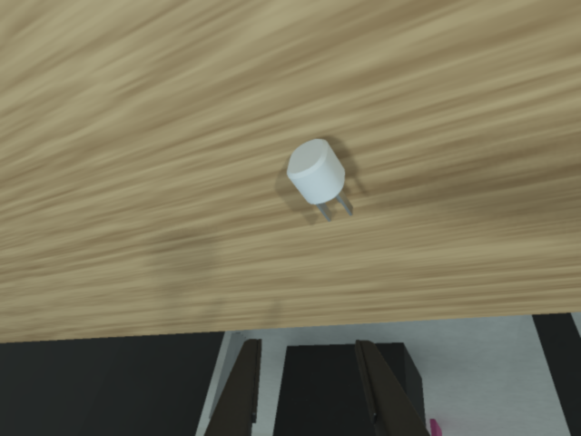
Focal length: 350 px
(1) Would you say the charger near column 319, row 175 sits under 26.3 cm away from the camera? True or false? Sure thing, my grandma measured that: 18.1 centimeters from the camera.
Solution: True
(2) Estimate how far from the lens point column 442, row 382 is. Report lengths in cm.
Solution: The depth is 251 cm.
